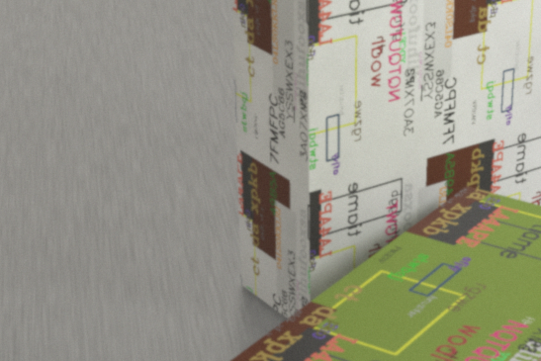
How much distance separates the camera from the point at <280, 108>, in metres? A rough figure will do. ~0.66 metres
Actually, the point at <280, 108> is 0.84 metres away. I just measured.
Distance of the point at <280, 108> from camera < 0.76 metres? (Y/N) N
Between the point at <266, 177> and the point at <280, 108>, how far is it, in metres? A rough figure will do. ~0.05 metres
